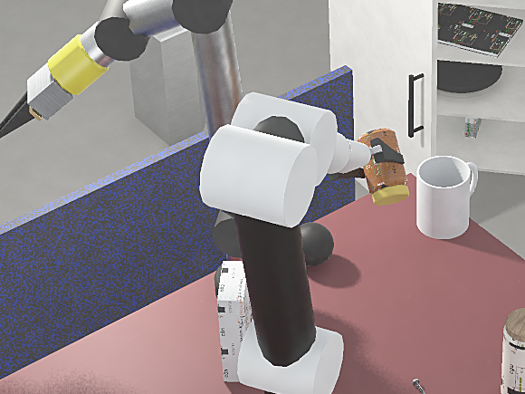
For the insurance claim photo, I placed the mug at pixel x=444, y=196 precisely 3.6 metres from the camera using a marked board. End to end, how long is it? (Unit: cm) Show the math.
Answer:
Distance from the camera = 360.0 cm, as given
Edge pixels: (446, 238), (447, 156)
Apparent size = sqrt((447 - 446)^2 + (238 - 156)^2) = 82 px
Focal length ≈ 2040 px
Actual size = distance from the camera * apparent size / focal length = 360.0 * 82 / 2040 = 14.5 cm
